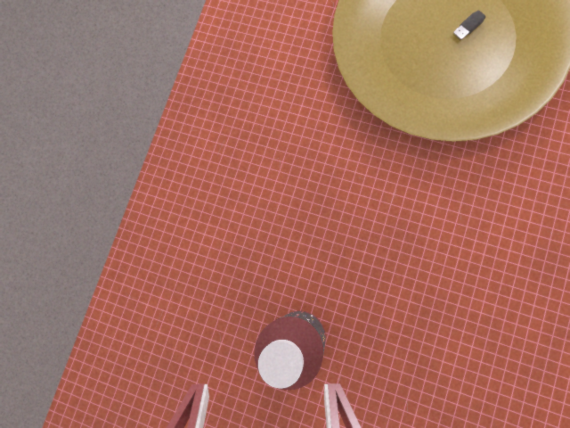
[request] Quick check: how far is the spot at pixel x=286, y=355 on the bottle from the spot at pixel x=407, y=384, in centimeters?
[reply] 20.9 centimetres.
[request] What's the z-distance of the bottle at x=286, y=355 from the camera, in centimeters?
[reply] 29.1 centimetres.
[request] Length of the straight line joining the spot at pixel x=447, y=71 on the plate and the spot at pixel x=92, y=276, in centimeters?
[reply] 108.6 centimetres.
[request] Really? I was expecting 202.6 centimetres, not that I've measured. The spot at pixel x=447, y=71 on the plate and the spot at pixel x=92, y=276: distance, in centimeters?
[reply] 108.6 centimetres.
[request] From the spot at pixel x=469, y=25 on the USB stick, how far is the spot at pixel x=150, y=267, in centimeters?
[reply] 45.3 centimetres.
